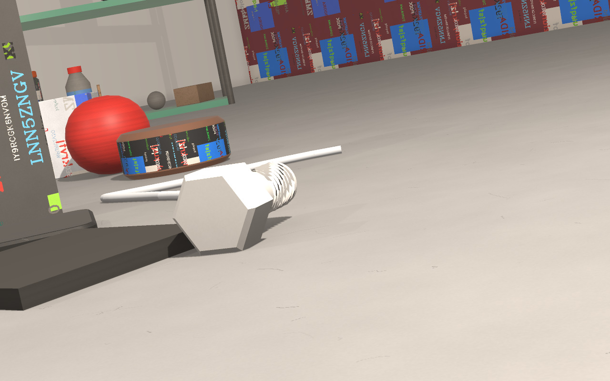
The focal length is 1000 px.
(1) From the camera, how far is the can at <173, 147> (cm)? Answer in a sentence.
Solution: Along the camera's viewing axis, the can at <173, 147> is 73.8 centimetres out.
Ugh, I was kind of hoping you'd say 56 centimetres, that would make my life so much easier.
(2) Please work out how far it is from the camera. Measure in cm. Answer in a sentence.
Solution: The range from the camera to the can at <173, 147> is 73.8 centimetres.
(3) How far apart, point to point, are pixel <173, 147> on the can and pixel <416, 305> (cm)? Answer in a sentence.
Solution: Between pixel <173, 147> on the can and pixel <416, 305>, the distance is 50.6 centimetres.
